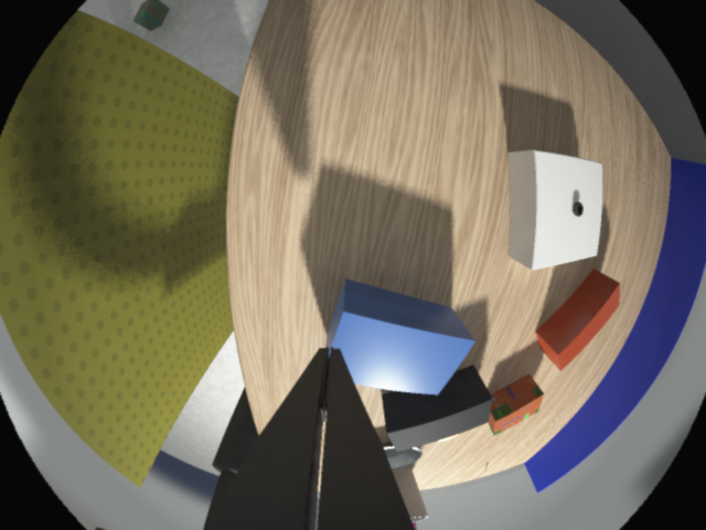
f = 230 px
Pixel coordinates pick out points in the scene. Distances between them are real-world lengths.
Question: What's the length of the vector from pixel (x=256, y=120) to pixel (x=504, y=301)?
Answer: Roughly 24.3 cm

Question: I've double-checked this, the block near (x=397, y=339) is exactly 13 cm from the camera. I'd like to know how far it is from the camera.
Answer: 13 cm

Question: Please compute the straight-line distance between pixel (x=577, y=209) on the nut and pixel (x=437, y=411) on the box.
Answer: Roughly 19.9 cm

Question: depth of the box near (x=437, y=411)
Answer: Roughly 16.8 cm

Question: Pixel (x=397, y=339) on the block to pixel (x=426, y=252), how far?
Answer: Roughly 6.6 cm

